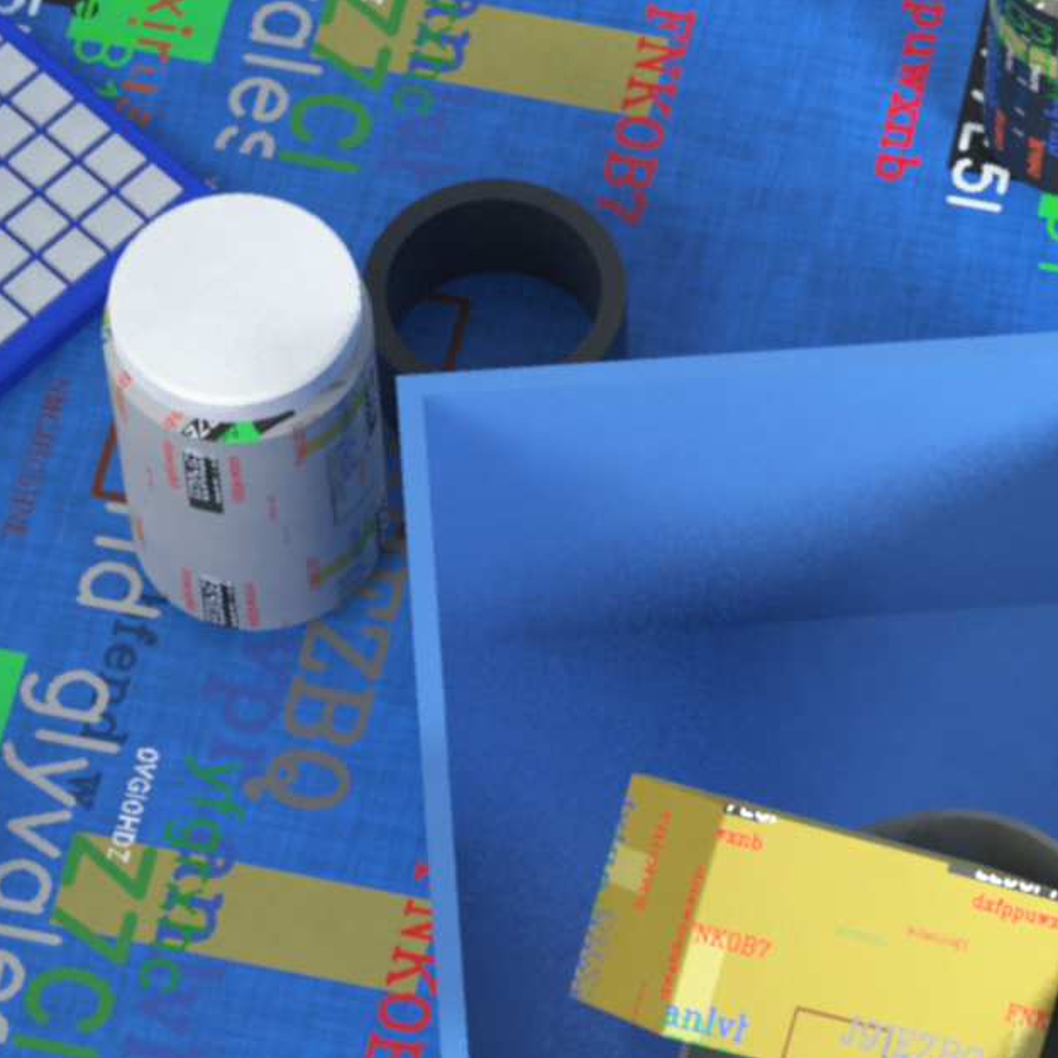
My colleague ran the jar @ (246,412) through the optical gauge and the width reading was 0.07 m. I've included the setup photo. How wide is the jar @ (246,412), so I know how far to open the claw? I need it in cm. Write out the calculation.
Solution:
Physical span ≈ 7.0 cm, as given
So the width is 7.0 cm.
